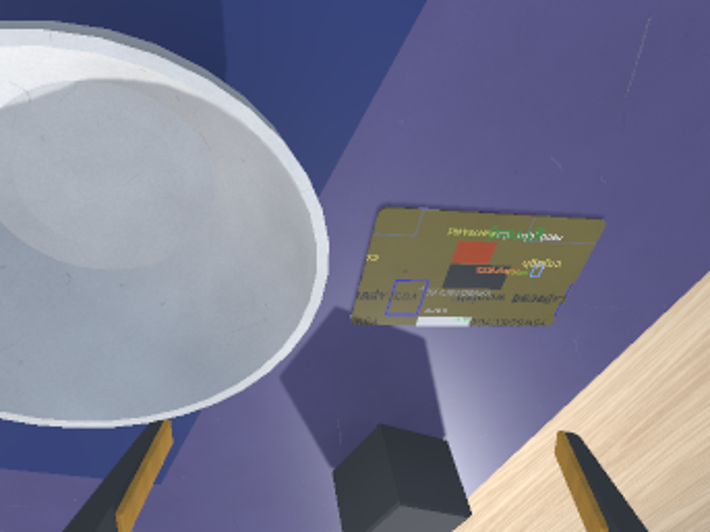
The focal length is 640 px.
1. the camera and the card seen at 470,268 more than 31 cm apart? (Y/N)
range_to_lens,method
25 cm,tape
N
